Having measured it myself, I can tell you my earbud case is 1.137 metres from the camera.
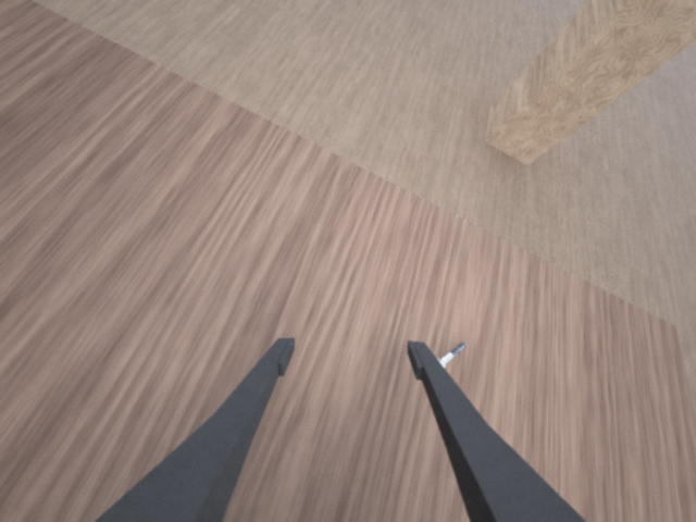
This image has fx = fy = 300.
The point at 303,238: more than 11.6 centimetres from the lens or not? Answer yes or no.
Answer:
yes
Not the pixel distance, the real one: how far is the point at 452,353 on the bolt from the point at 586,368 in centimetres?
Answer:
11.2 centimetres
